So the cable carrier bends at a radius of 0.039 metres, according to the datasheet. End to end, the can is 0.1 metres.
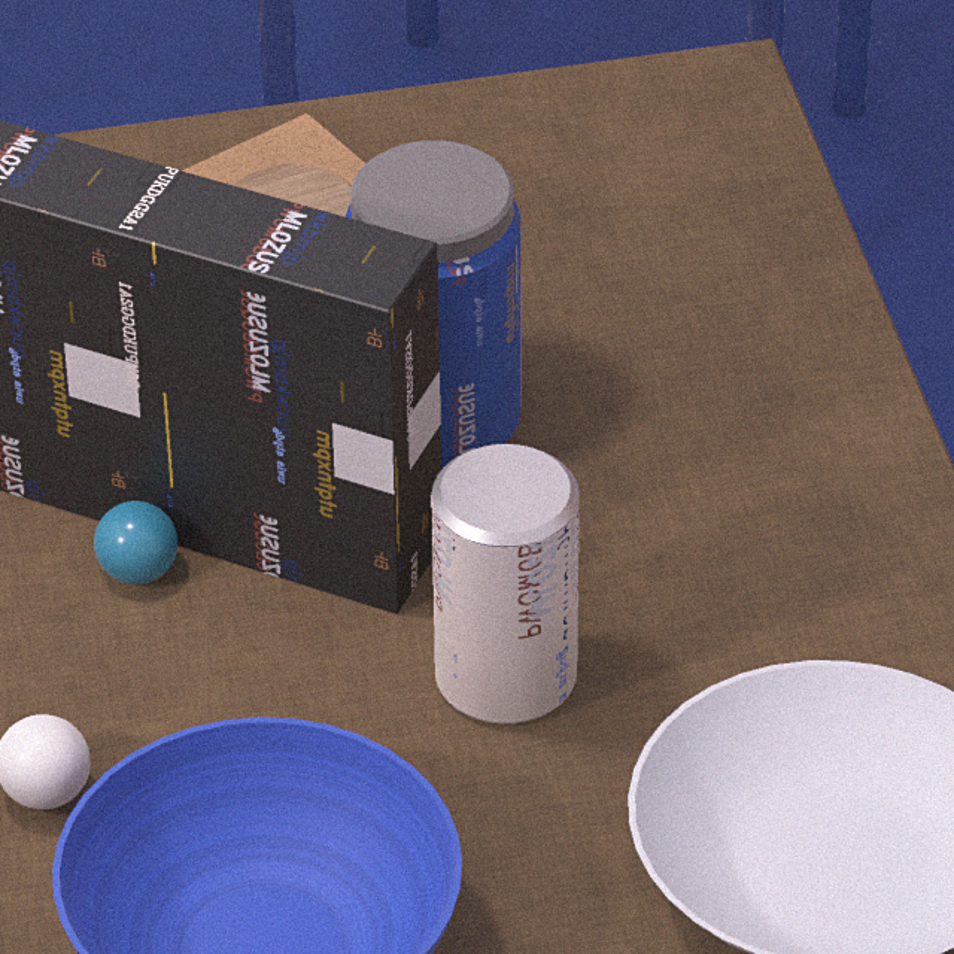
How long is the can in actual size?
It's 0.1 metres, as stated.
